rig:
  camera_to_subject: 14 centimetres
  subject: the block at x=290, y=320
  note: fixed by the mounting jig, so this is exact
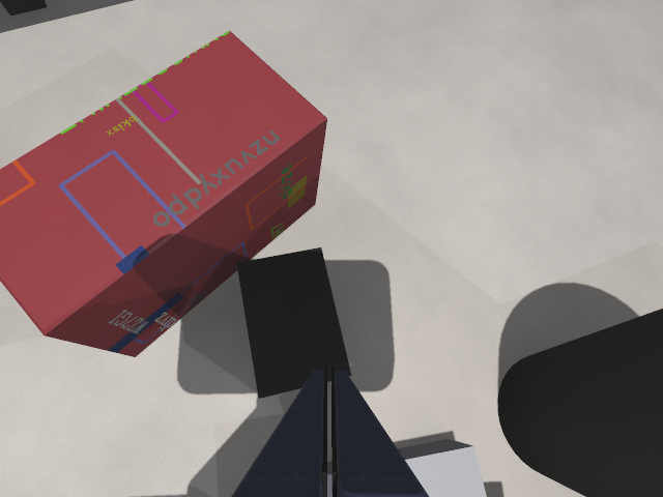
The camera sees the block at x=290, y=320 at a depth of 14 centimetres.
